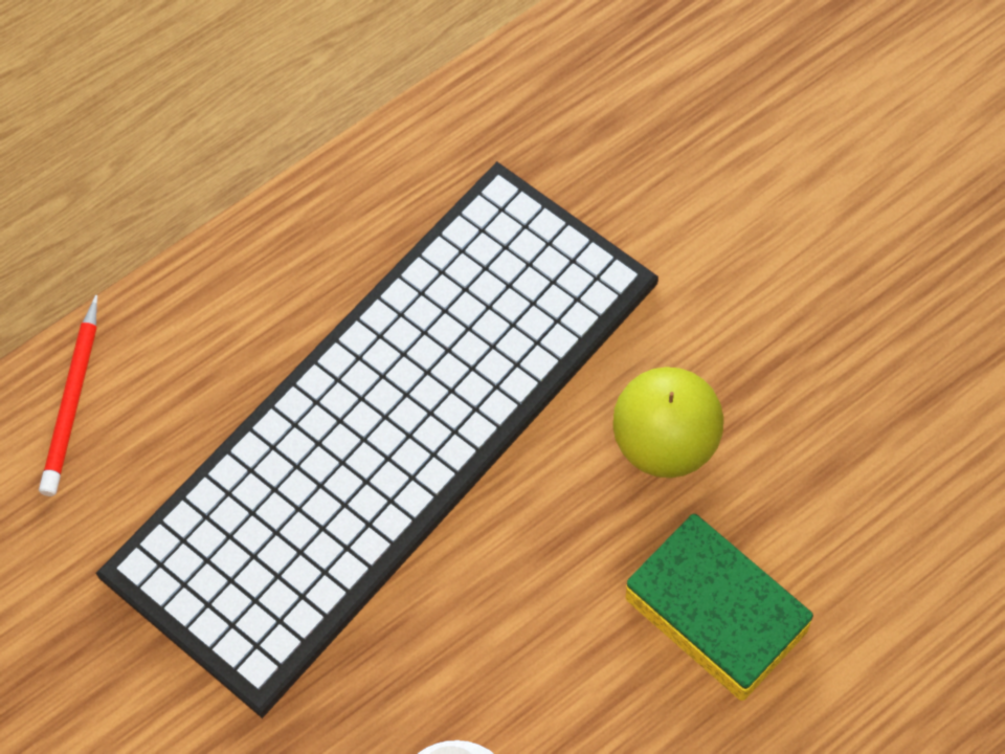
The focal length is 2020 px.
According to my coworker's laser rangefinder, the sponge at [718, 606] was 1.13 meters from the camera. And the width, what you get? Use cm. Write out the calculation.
Depth = 113.0 cm (your figure)
Endpoints: (680, 648), (754, 564)
Apparent size = √((754 − 680)² + (648 − 564)²) = 112 px
Physical size = depth × apparent size / focal length = 113.0 × 112 / 2020 = 6.3 cm
